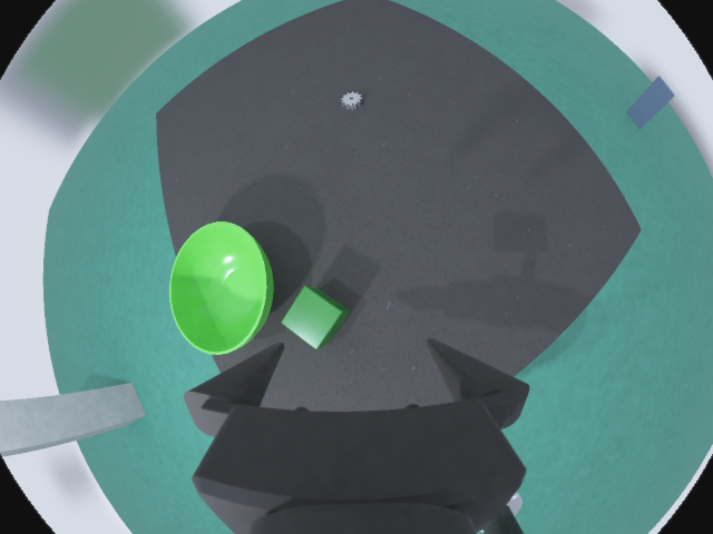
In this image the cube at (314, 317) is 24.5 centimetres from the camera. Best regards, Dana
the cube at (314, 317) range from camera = 24.5 centimetres
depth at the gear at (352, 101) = 32.4 centimetres
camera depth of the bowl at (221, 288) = 31.4 centimetres
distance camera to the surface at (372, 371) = 27.4 centimetres
